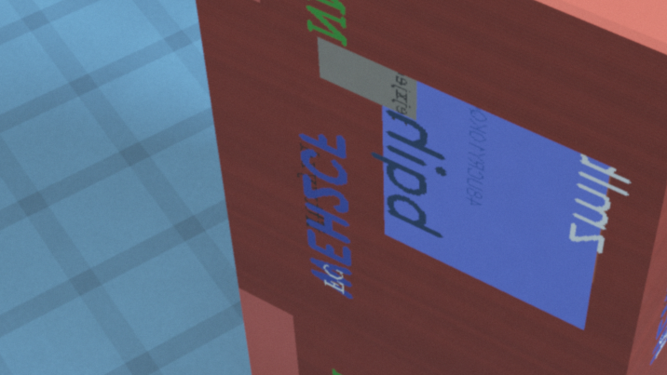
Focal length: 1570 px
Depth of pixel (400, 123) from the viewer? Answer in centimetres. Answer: 20.9
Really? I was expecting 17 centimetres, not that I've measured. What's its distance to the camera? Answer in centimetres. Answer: 20.9
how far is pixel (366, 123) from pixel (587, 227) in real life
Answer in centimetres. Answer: 3.4
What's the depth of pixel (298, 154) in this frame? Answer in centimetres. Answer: 22.9
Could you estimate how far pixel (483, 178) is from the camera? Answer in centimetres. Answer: 20.7
